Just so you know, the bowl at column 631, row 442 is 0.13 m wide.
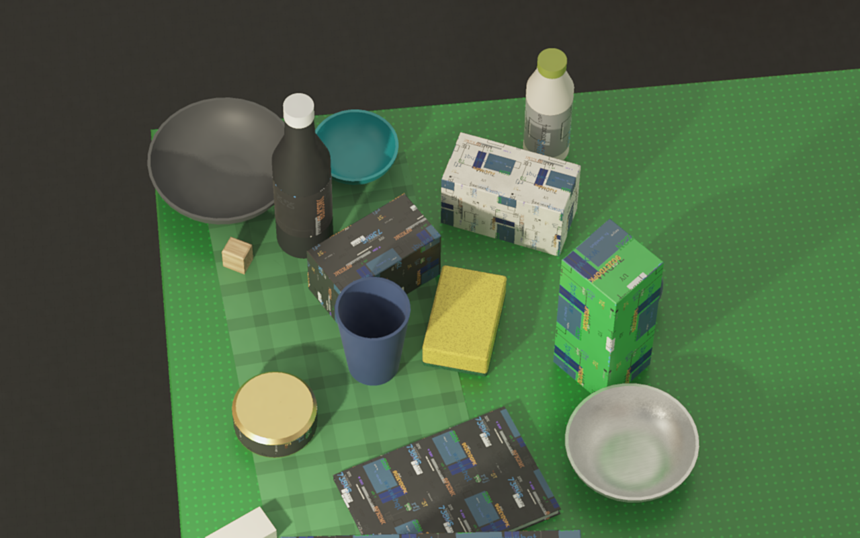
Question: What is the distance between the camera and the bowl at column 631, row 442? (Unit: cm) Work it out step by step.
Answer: Actual size = 13.0 cm (from the question)
Endpoints: (587, 397), (676, 487)
Apparent size = sqrt((676 - 587)**2 + (487 - 397)**2) = 127 px
Focal length ~ 2980 px
Distance from the camera = focal length * actual size / apparent size = 2980 * 13.0 / 127 = 305.0 cm
